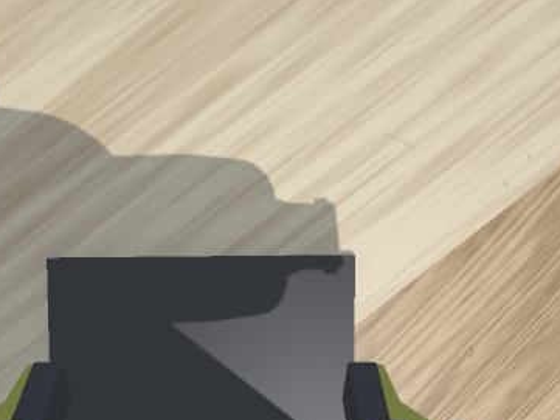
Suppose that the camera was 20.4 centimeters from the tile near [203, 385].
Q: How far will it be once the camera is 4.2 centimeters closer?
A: 16.2 centimeters
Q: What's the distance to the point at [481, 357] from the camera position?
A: 21.9 centimeters
